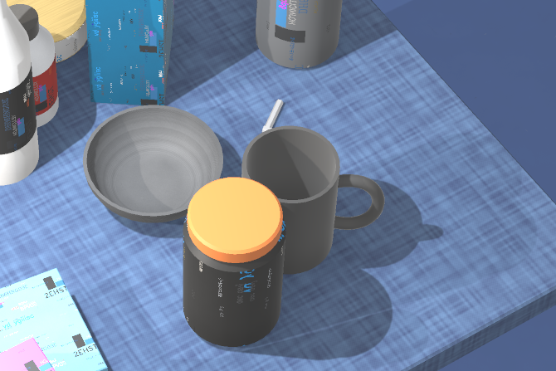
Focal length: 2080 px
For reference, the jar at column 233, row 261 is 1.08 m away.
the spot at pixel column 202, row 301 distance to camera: 1.12 m
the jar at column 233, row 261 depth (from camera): 1.08 m
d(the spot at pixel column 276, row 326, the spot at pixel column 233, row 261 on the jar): 0.09 m
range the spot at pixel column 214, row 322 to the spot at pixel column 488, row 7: 0.85 m
